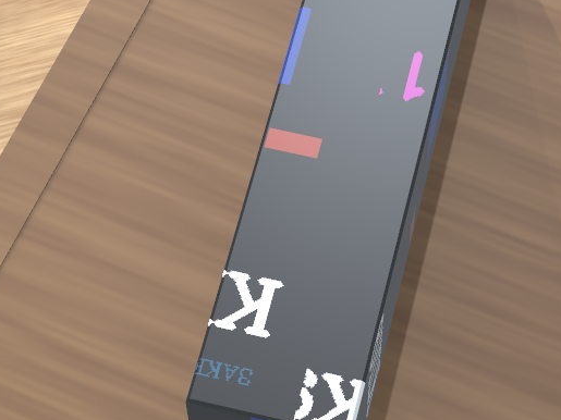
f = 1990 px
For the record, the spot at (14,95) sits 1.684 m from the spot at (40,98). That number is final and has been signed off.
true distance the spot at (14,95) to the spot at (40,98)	1.684 m
